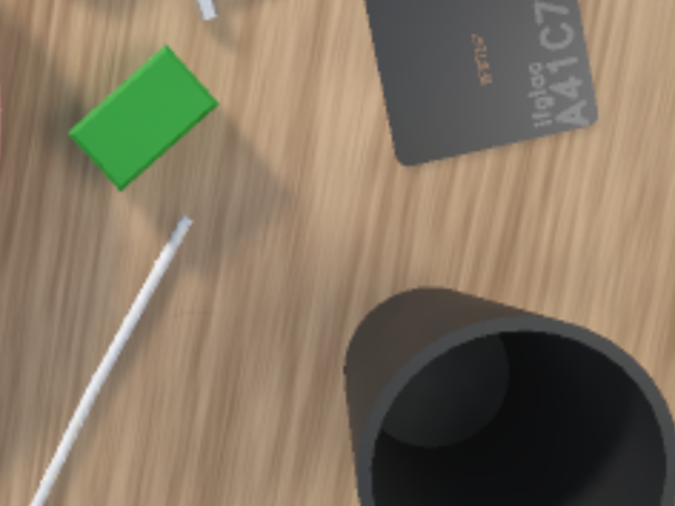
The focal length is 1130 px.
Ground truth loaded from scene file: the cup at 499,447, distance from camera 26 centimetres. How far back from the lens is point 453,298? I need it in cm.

The camera is 24 centimetres from point 453,298.

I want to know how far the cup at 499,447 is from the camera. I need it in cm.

From what you told me, 26 centimetres.

